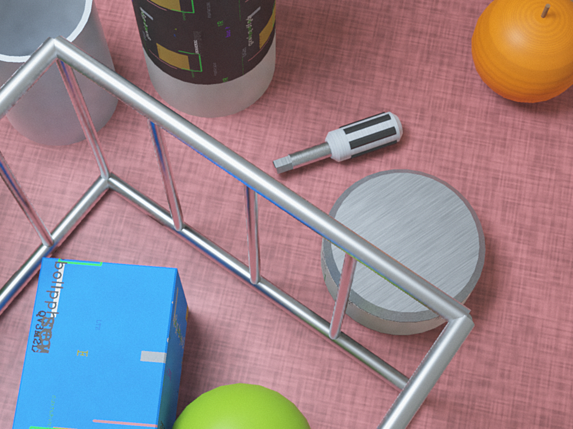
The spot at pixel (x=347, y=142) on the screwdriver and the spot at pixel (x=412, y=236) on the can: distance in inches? 2.8 in.
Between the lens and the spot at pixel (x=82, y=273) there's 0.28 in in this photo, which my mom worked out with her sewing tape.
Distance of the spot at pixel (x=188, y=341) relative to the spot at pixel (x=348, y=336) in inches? 3.3 in.
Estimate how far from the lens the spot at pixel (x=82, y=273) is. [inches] Roughly 18.6 in. The 0.28 in figure must have the wrong number or unit.
